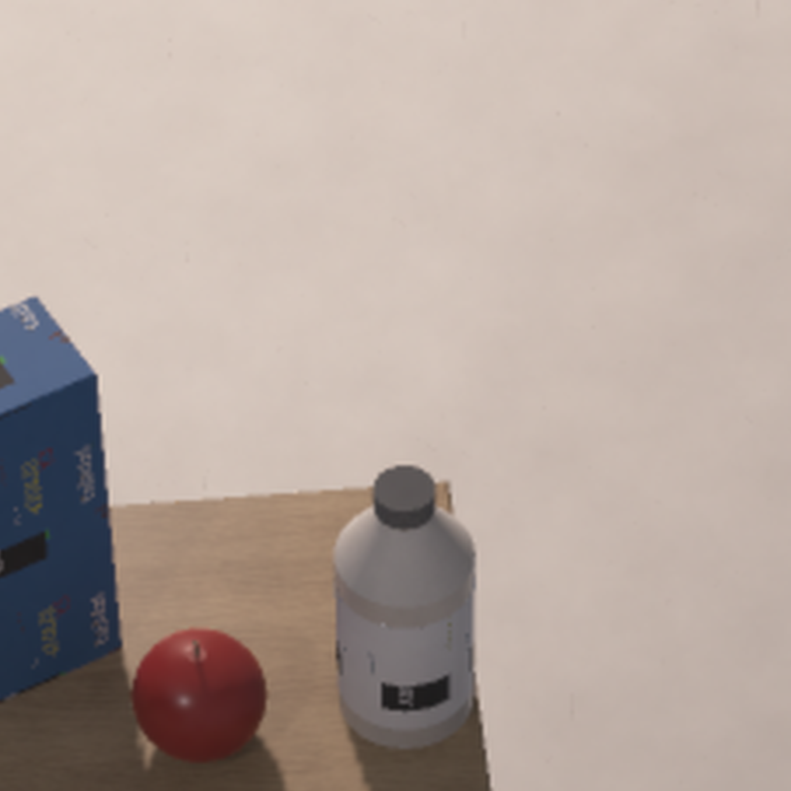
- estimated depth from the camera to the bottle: 190cm
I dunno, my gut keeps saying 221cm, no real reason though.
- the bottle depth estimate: 190cm
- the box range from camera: 190cm
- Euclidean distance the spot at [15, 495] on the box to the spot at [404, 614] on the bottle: 20cm
